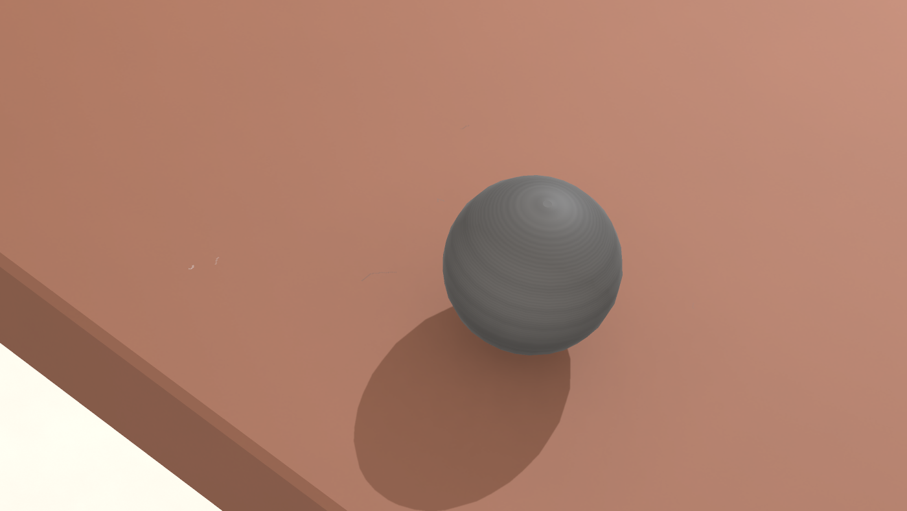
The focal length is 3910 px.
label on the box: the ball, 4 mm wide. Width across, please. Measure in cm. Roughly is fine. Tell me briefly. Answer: 4 mm can't be right. It looks like about 4cm.
